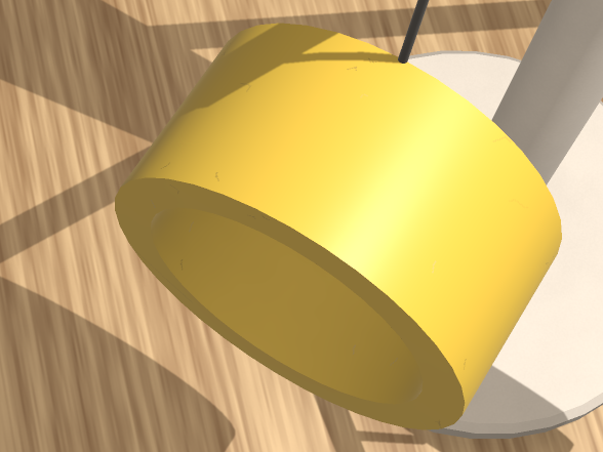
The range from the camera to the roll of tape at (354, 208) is 30.6 centimeters.
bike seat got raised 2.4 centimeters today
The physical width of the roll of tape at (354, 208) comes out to 9.3 centimeters.
